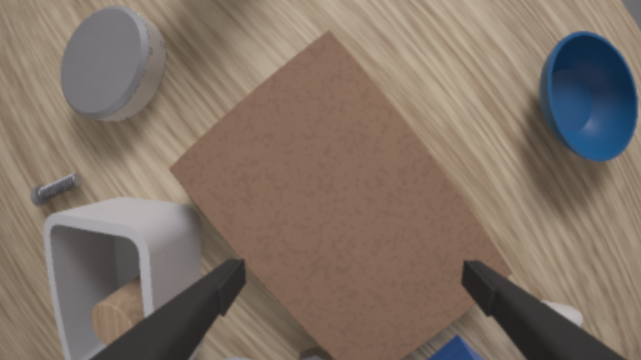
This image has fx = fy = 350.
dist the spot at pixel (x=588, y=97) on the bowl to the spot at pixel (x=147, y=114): 34.7 centimetres
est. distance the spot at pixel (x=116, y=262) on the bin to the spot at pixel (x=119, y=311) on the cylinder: 8.7 centimetres
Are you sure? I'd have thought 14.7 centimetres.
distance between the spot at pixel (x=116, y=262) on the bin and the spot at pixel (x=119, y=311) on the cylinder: 8.7 centimetres
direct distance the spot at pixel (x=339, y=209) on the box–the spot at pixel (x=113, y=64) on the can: 18.1 centimetres
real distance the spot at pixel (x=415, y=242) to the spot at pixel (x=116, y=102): 21.3 centimetres
